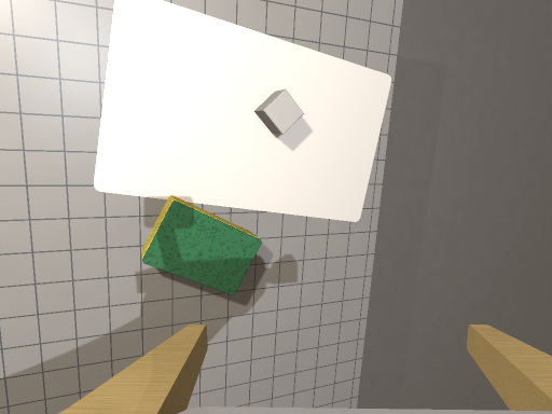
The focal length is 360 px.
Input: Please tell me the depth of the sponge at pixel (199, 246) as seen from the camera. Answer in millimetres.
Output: 398 millimeters
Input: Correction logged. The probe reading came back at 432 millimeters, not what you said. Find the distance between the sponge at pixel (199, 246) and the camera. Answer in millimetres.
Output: 432 millimeters
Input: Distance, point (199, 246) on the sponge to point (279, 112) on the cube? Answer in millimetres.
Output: 186 millimeters
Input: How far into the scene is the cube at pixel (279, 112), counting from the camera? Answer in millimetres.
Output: 437 millimeters
